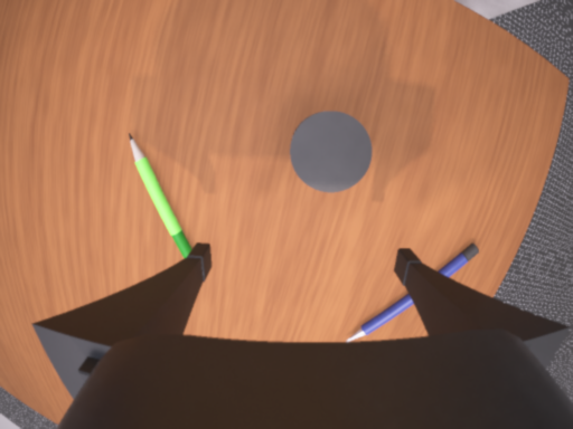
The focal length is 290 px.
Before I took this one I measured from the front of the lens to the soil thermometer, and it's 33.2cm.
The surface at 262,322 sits 20.9cm from the camera.
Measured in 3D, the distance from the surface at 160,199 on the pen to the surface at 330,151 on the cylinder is 10.7cm.
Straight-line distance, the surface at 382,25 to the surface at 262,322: 21.6cm.
